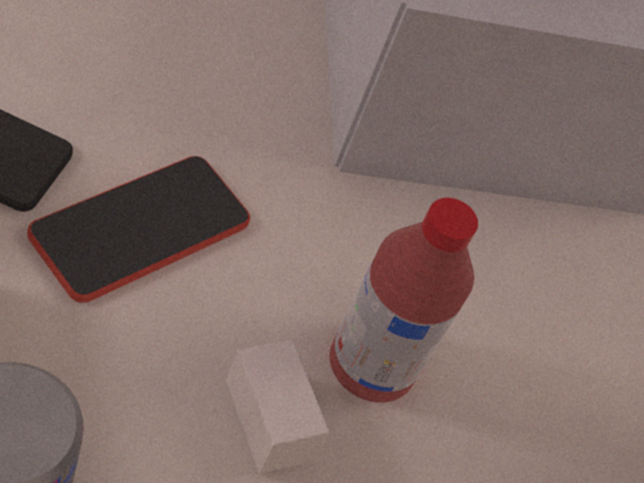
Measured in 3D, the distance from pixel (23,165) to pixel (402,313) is 29.1cm.
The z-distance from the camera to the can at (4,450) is 59.3cm.
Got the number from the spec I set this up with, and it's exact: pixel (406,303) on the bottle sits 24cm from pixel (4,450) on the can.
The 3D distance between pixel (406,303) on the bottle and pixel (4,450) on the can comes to 24cm.
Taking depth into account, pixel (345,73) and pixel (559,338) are 24.9cm apart.
